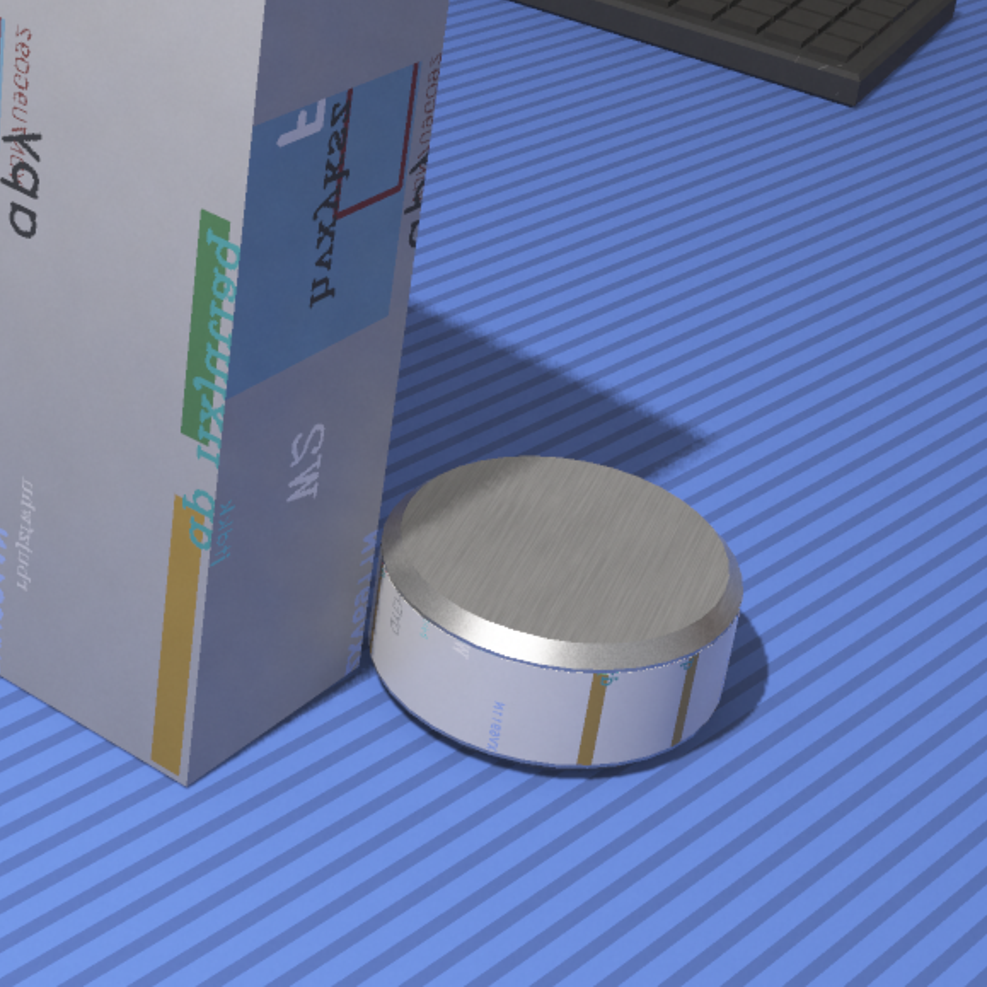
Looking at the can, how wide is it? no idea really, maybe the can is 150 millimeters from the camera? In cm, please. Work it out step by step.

Depth ≈ 54.4 cm
Edges: (375, 578), (730, 649)
Span in pixels = √((730 - 375)² + (649 - 578)²) = 362 px
Focal length ≈ 2410 px
True span = depth · span in pixels / focal length = 54.4 · 362 / 2410 = 8.2 cm
